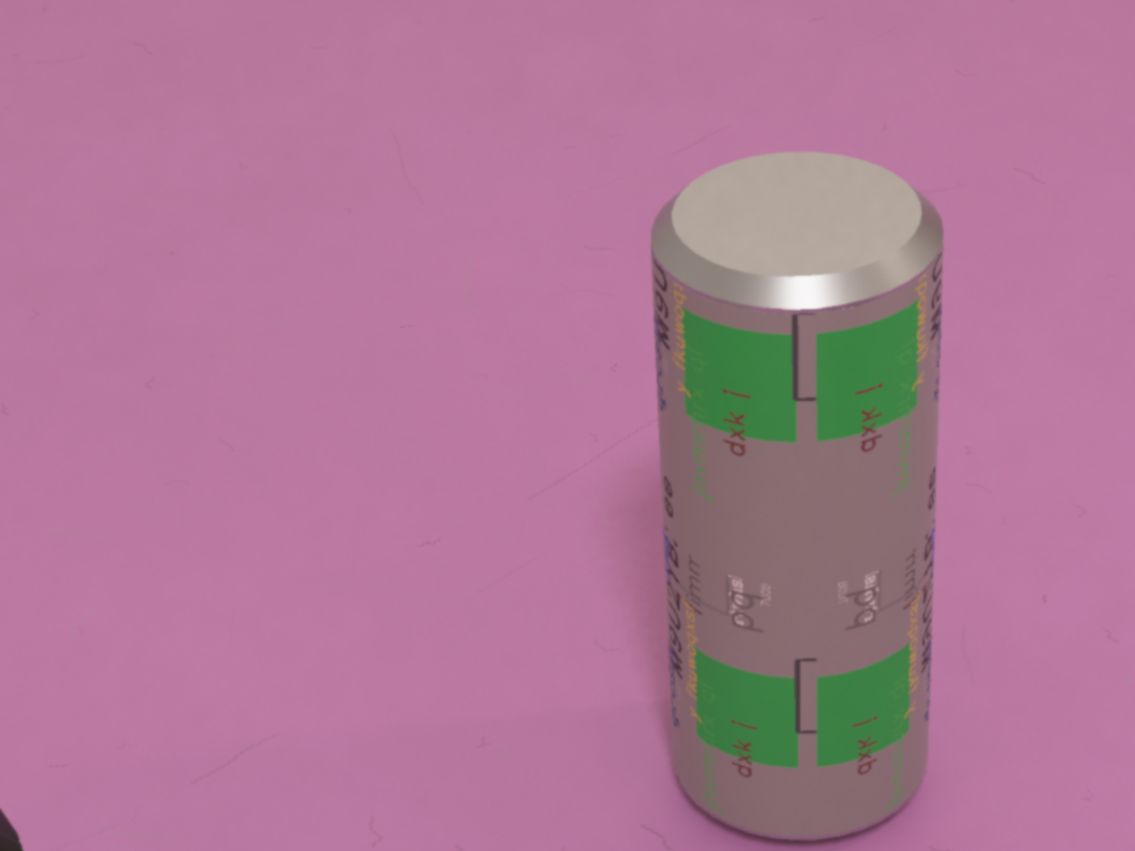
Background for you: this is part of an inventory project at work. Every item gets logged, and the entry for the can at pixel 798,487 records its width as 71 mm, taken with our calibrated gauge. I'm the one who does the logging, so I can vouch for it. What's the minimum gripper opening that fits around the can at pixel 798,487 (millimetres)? 71 mm.
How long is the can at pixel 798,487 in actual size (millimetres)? 191 mm.
